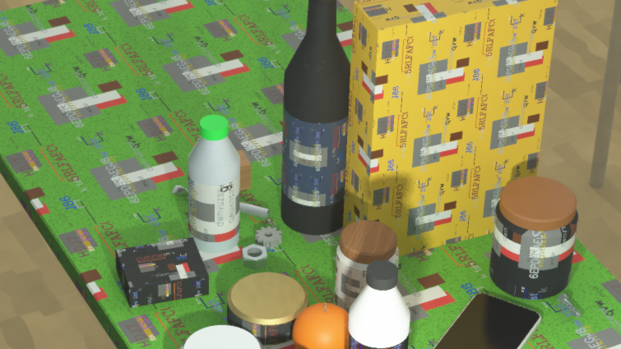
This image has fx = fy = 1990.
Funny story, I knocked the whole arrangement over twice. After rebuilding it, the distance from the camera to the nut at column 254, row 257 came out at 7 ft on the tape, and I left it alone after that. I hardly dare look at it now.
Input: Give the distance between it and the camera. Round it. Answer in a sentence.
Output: No need to estimate: it's 7 ft.
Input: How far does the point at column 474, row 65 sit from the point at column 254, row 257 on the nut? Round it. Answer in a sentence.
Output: I get 1 ft.
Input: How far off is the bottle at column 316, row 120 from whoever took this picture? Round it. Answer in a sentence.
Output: That's 7 ft.
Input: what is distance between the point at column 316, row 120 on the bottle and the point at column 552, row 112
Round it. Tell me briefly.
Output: 6 ft
